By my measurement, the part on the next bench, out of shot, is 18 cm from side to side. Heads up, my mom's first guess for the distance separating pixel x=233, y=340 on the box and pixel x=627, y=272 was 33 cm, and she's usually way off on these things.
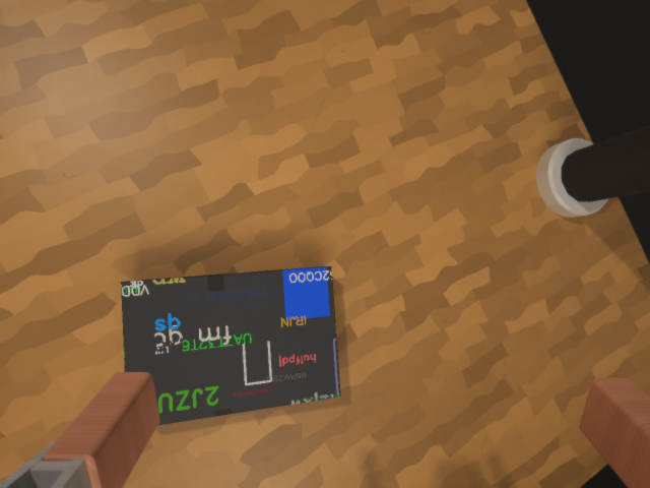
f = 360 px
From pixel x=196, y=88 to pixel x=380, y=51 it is 20 cm.
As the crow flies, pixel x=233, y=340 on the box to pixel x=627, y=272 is 47 cm.
